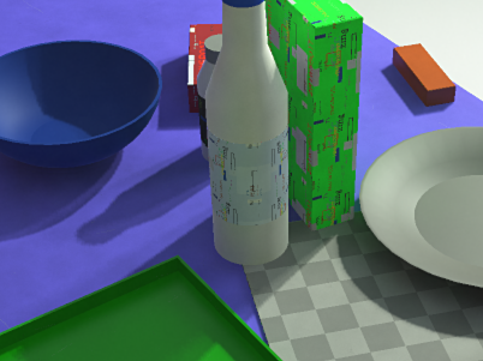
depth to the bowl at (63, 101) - 99.7 cm.
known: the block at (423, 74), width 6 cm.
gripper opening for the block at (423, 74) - 6 cm.
